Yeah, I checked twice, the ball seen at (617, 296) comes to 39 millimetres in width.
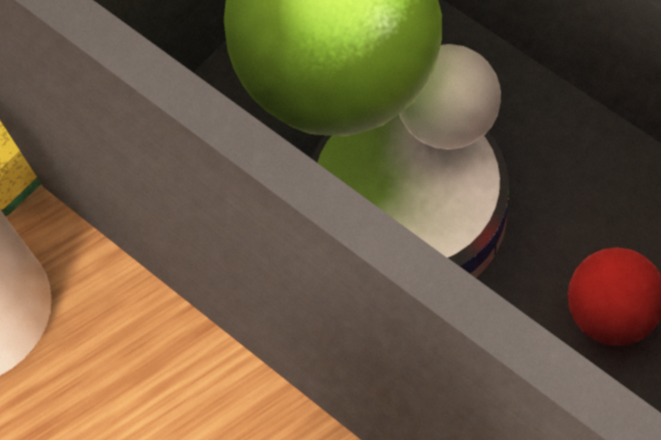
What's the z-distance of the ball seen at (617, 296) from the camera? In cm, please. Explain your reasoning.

Real size = 3.9 cm (as stated)
Edges: (573, 274), (660, 318)
Apparent size = √((660 − 573)² + (318 − 274)²) = 97 px
Focal length ≈ 1300 px
Distance = focal length × real size / apparent size = 1300 × 3.9 / 97 = 52.3 cm
